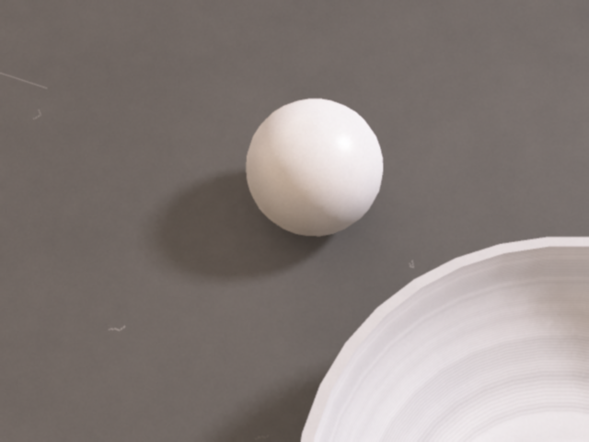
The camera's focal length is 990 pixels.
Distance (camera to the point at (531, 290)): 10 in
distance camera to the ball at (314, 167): 10.4 in.
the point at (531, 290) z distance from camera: 10 in.
